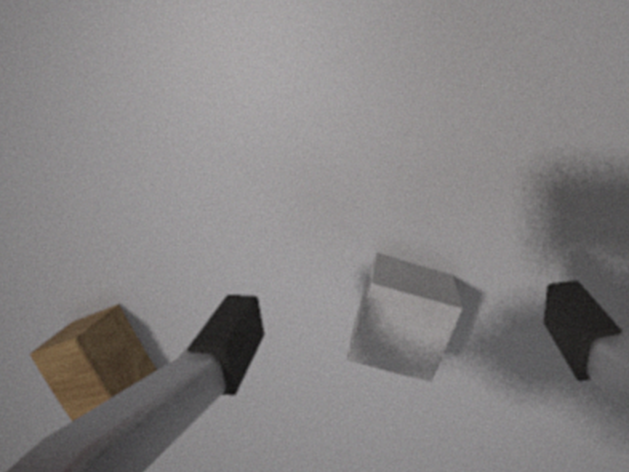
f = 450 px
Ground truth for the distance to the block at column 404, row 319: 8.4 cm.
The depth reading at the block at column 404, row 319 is 8.4 cm.
